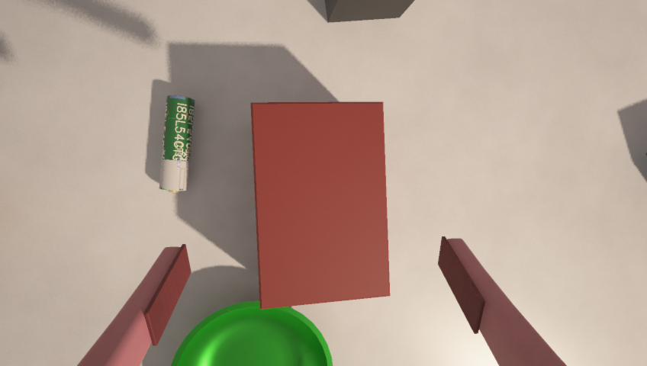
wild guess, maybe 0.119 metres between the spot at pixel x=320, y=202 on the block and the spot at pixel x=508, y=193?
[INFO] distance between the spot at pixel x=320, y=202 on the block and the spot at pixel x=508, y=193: 0.144 metres
